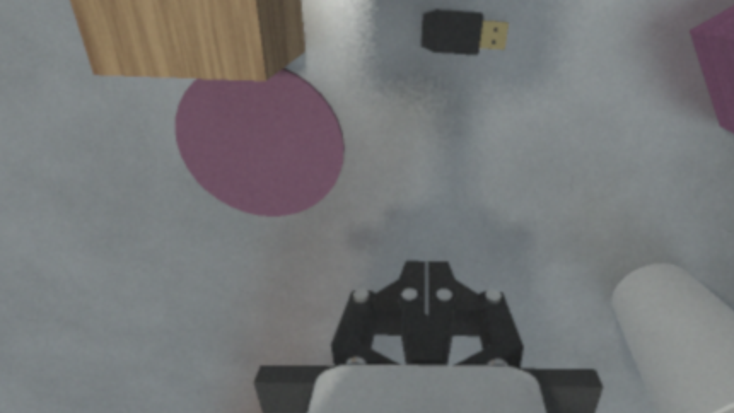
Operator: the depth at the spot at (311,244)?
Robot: 25.4 cm.
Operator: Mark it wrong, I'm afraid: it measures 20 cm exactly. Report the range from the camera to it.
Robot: 20 cm.
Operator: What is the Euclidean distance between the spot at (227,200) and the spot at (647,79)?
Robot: 18 cm.
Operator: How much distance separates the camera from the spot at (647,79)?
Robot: 14.4 cm.
